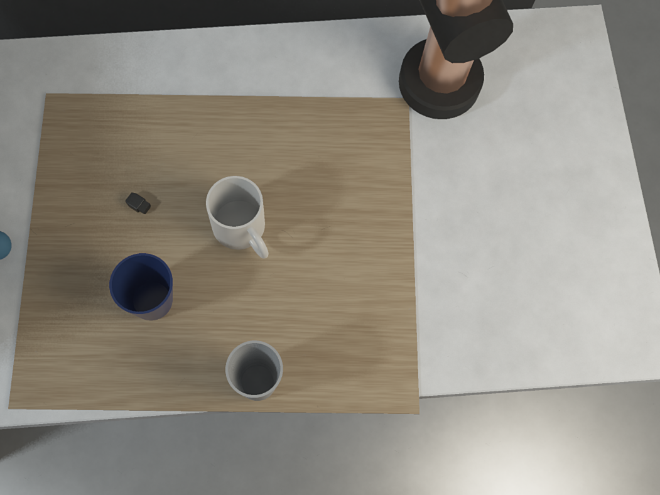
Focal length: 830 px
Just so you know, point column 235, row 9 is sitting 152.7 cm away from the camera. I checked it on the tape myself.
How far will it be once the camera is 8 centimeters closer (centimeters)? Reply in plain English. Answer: That comes to 144.7 centimeters.
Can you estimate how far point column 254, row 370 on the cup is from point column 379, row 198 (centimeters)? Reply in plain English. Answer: It comes to 29.3 centimeters.
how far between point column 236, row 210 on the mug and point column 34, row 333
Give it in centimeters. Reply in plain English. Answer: 31 centimeters
